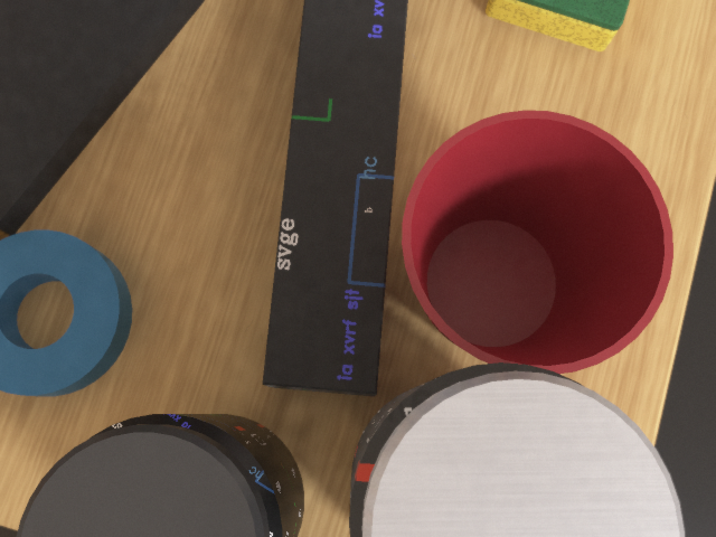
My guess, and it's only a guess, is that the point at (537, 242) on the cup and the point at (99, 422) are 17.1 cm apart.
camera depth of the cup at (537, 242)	33.8 cm.
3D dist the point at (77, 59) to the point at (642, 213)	24.9 cm.
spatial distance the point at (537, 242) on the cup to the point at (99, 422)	20.8 cm.
